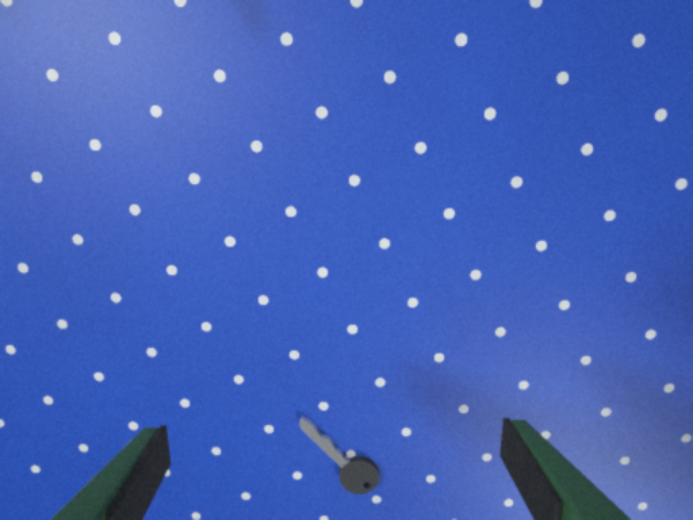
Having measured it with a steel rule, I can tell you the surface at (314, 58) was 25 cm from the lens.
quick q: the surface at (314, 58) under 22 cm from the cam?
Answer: No
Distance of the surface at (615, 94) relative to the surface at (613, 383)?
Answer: About 18 cm
